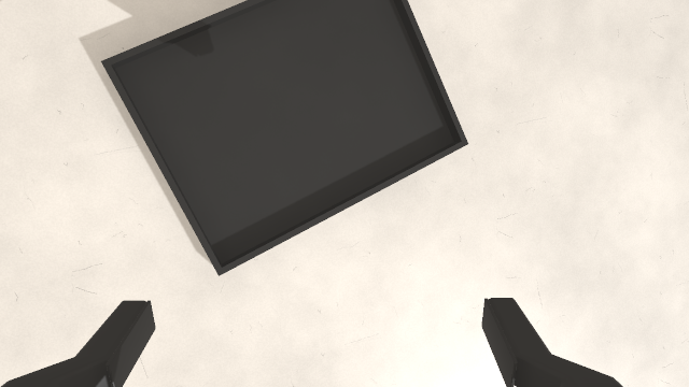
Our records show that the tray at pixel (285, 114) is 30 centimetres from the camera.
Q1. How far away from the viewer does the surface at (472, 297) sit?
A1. ~34.5 centimetres

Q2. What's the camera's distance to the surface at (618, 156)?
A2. ~36.7 centimetres

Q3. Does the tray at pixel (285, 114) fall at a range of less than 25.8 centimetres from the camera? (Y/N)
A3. N

